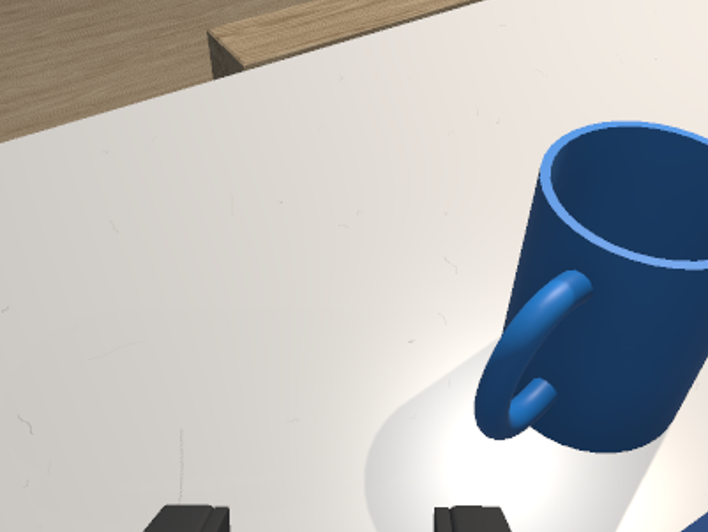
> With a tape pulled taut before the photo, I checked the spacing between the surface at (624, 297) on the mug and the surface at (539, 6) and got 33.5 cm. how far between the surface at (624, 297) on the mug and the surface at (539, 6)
33.5 cm.
